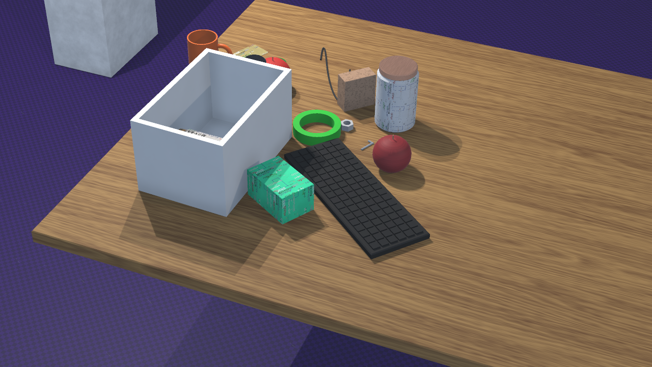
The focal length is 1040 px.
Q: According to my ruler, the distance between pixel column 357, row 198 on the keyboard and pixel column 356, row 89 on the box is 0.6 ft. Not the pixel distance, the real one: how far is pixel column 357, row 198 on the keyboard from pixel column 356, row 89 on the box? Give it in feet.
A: 0.6
